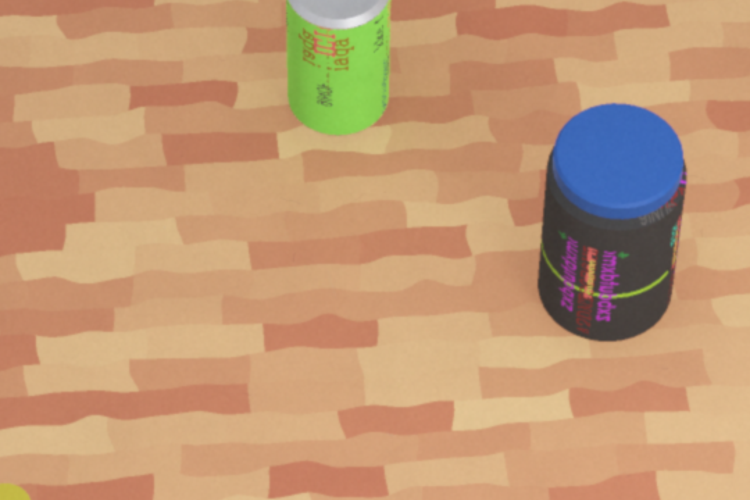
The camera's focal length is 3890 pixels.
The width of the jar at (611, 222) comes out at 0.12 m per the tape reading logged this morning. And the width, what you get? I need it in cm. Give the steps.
Real size = 12.0 cm (your figure)
No estimate is needed, so the answer is 12.0 cm.
